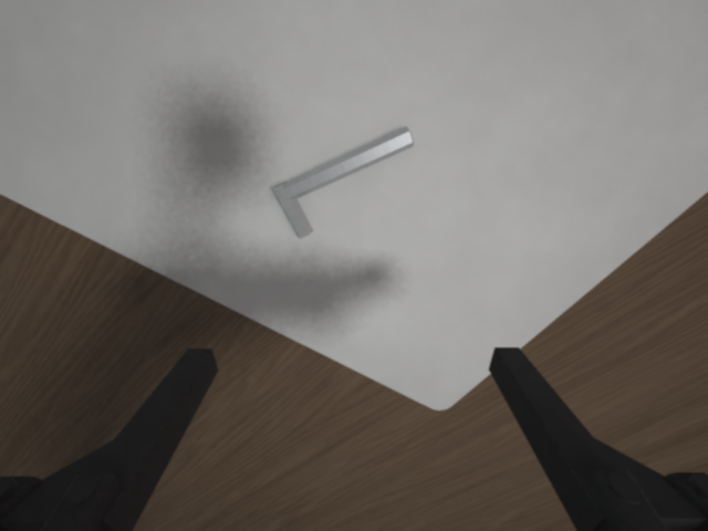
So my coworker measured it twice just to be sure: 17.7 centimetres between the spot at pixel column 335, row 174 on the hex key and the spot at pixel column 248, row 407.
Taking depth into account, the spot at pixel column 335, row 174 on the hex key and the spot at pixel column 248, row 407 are 17.7 centimetres apart.
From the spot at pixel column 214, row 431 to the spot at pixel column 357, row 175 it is 21.8 centimetres.
